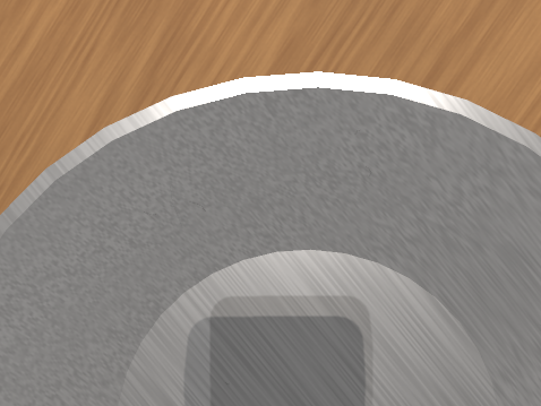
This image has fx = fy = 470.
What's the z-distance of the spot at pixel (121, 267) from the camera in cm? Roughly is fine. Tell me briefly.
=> I'd estimate 11 cm.
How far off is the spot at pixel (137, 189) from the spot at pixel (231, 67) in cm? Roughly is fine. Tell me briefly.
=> About 4 cm.
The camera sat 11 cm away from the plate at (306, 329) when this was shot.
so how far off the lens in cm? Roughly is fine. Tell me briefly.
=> The stated value is 11 cm.
